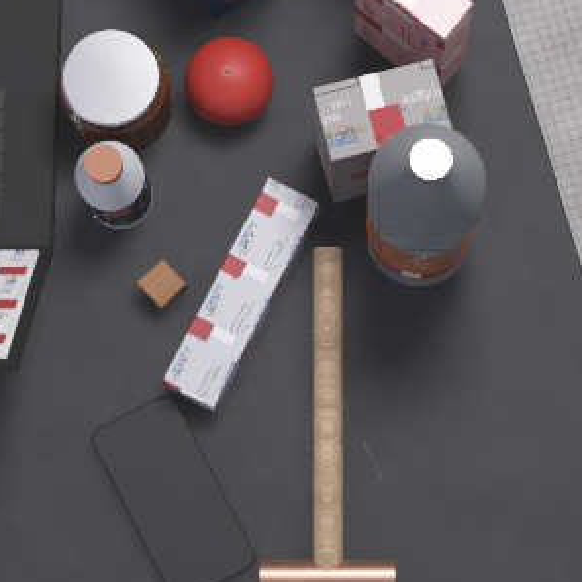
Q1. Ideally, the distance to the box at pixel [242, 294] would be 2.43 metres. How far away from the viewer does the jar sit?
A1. 1.9 metres, roughly.

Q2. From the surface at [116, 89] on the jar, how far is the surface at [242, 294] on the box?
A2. I'd say 0.2 metres.

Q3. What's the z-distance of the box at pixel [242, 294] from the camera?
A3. I'd say 1.93 metres.

